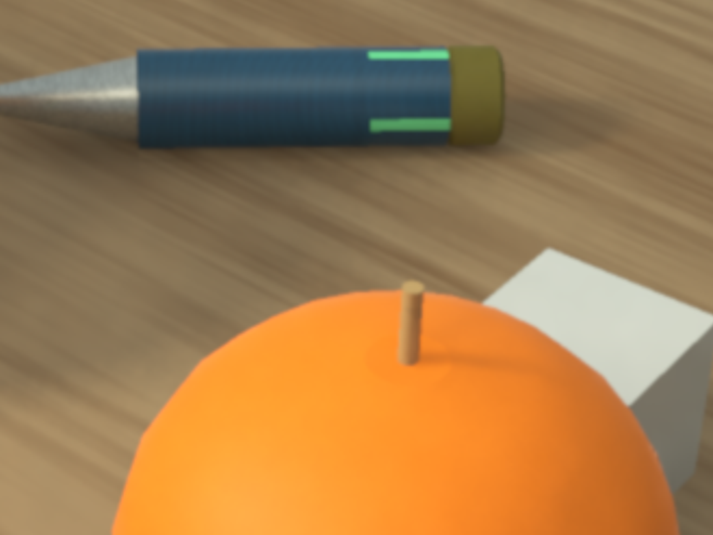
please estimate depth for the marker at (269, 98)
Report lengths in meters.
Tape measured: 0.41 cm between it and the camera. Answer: It looks closer to 0.409m, so I'd double-check that 0.41 cm.
